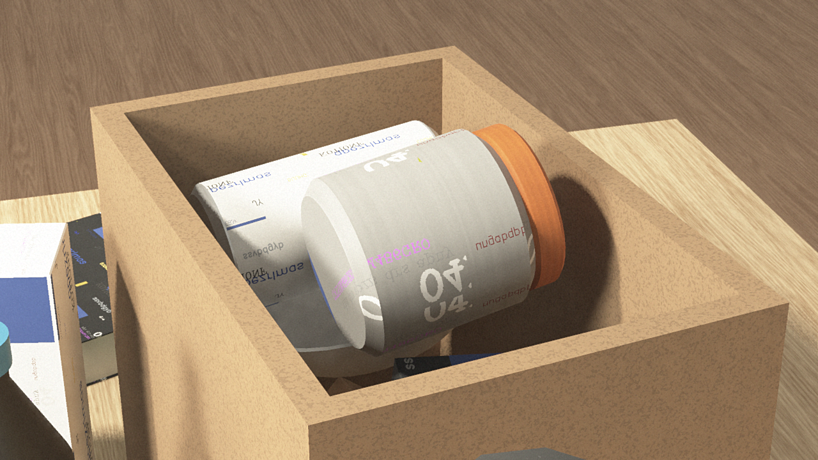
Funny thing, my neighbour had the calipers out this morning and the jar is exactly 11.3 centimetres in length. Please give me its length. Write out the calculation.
Actual size: about 11.3 cm, as given
So the length is 11.3 cm.
